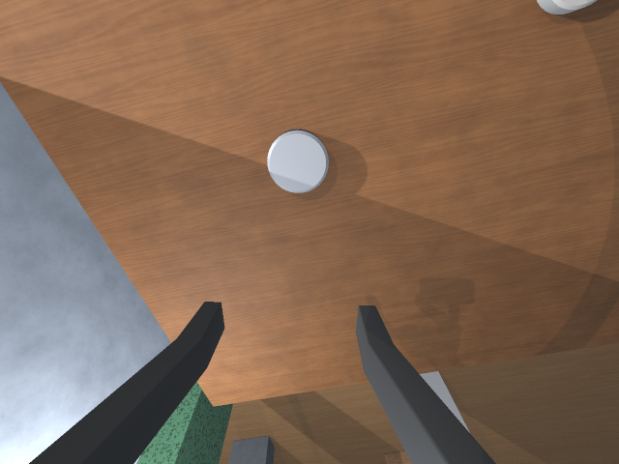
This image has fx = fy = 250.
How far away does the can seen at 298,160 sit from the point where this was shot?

About 13.5 inches

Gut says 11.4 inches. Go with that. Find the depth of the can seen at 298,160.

About 13.5 inches

